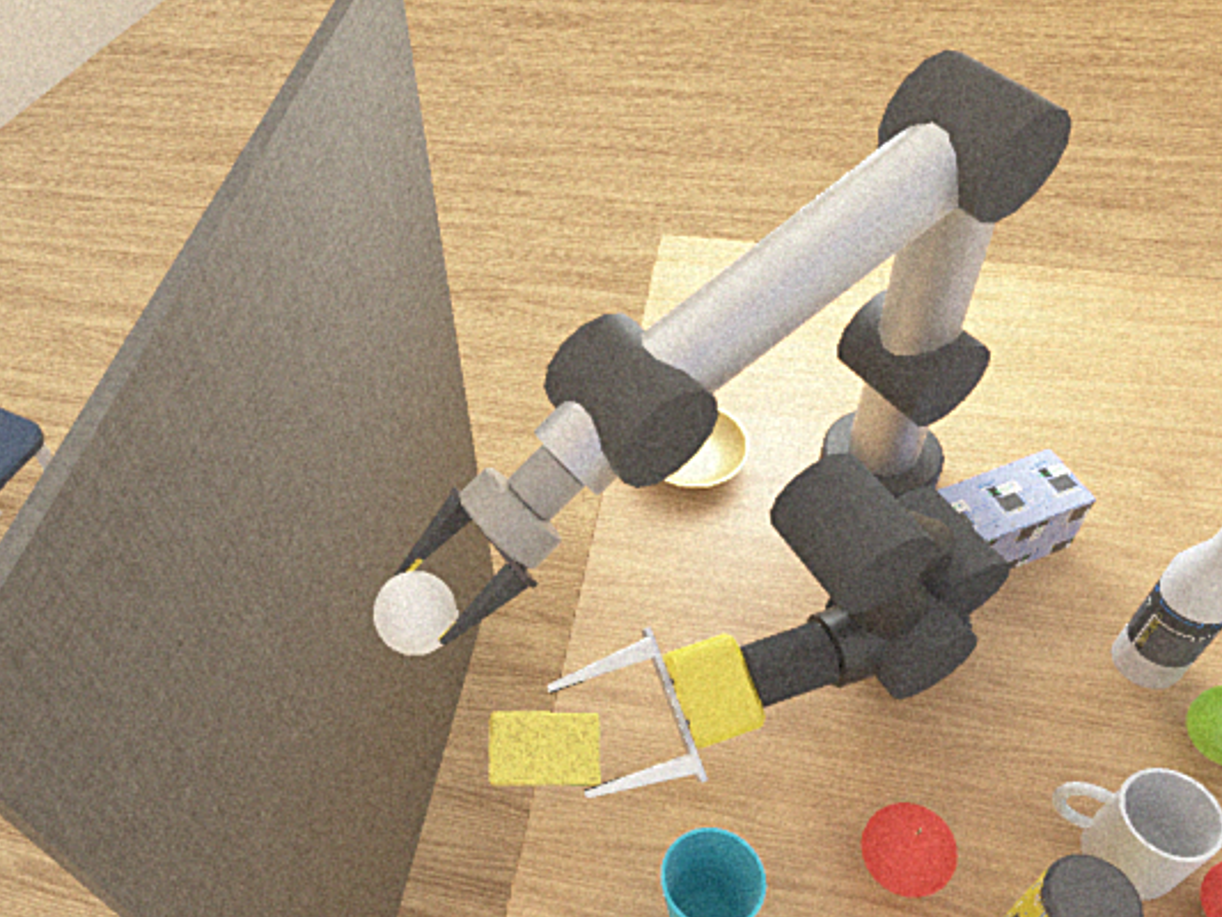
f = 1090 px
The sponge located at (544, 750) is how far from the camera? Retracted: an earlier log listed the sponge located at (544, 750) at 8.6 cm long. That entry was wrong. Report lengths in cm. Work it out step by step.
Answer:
Real size: about 8.8 cm
Edges: (489, 748), (599, 748)
Size in the image = 599 - 489 = 110 px
Depth = focal length * real size / size in the image = 1090 * 8.8 / 110 = 87.2 cm
